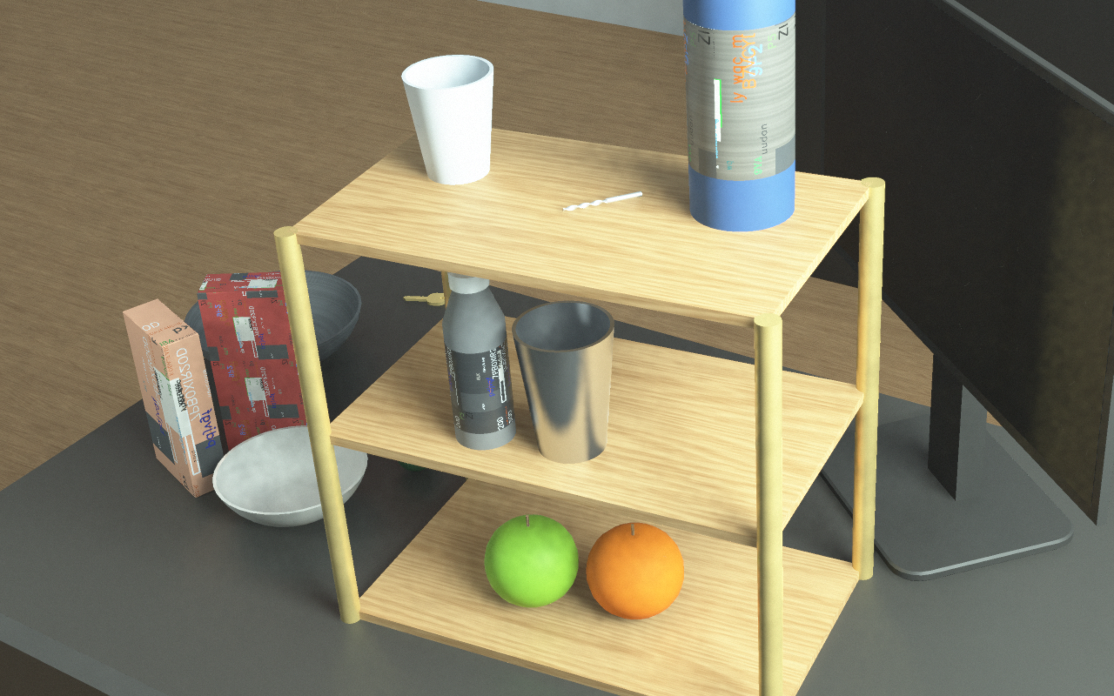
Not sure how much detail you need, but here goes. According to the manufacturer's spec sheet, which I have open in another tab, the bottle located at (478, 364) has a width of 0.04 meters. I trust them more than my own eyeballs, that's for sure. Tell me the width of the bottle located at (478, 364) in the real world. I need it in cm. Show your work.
Real size ~ 4.0 cm (from the question)
So the width is 4.0 cm.
